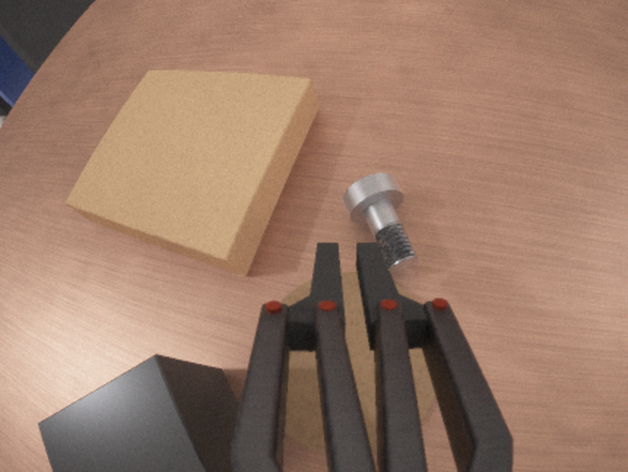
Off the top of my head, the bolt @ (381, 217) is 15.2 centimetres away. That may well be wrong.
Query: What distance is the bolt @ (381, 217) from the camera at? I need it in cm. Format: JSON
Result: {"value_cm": 18.6}
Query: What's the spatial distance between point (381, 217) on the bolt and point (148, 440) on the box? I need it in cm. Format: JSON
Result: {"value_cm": 14.5}
